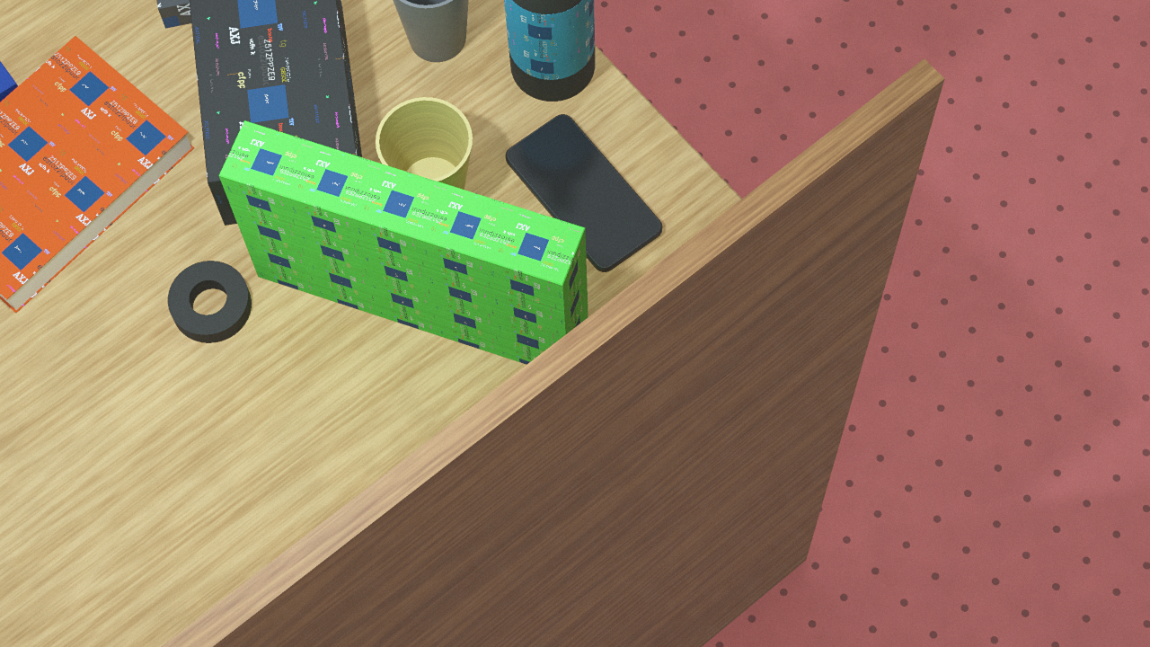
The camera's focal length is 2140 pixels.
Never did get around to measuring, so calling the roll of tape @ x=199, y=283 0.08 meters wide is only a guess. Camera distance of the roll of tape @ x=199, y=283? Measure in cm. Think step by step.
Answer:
Actual size ≈ 6.8 cm
Edge pixels: (173, 319), (245, 283)
Apparent size = sqrt((245 - 173)^2 + (319 - 283)^2) = 80 px
Depth = focal length * actual size / apparent size = 2140 * 6.8 / 80 = 181.9 cm
